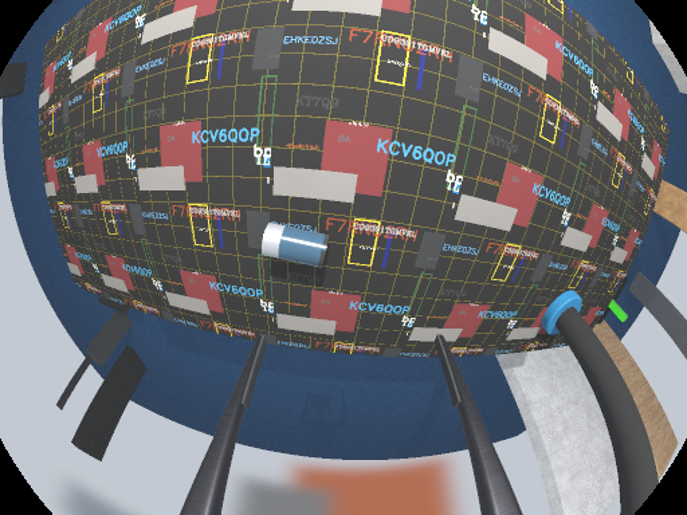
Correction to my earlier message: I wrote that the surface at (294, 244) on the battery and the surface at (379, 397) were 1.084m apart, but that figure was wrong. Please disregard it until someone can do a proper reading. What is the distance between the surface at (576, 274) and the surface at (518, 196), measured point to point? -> 0.216m.
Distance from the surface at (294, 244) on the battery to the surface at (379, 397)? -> 2.033m.
